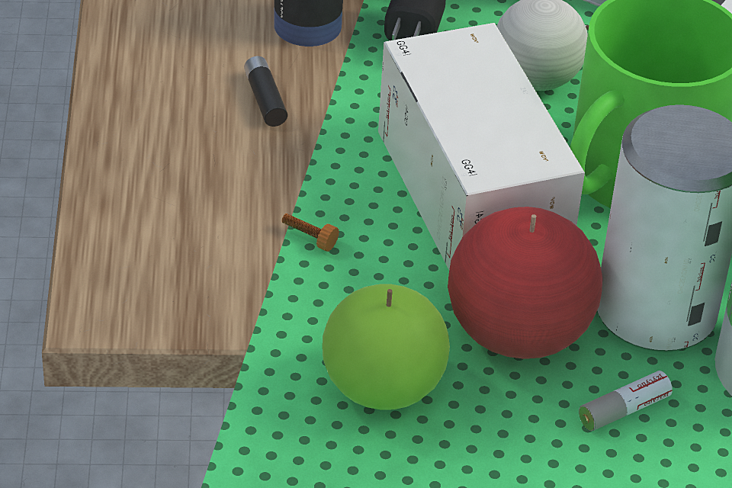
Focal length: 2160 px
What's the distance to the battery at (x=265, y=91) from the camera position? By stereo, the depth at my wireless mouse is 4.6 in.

Around 50 in

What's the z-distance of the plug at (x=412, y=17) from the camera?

Around 51.5 in

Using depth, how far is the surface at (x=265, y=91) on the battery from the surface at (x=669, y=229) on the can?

Around 11.6 in

